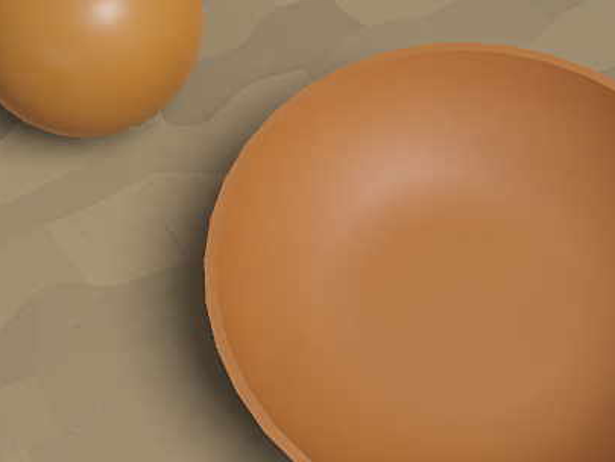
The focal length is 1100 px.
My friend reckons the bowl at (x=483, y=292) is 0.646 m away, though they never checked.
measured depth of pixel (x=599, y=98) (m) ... 0.314
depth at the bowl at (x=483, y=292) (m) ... 0.313
